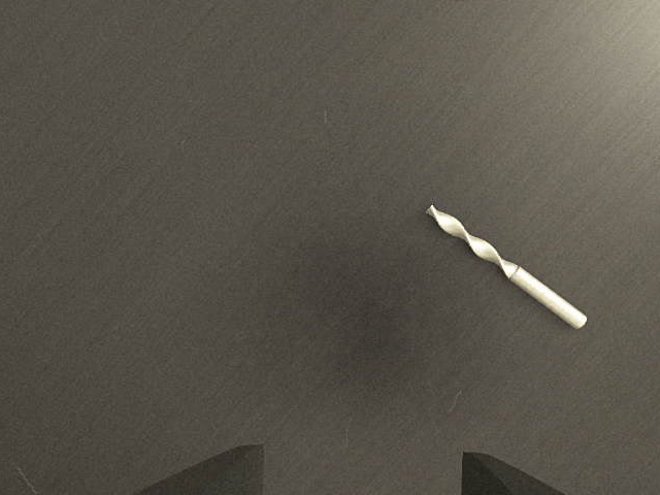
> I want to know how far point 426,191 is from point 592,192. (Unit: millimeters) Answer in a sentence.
Point 426,191 and point 592,192 are 58 mm apart.
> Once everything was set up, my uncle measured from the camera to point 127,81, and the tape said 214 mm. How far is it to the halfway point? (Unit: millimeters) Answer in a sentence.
That would be 107 mm.
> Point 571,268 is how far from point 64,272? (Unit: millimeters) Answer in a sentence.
The 3D distance between point 64,272 and point 571,268 comes to 181 mm.
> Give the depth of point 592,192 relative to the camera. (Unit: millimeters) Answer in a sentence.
The distance from the camera to point 592,192 is 202 mm.
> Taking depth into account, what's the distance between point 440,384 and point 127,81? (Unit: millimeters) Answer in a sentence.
From point 440,384 to point 127,81 it is 155 mm.
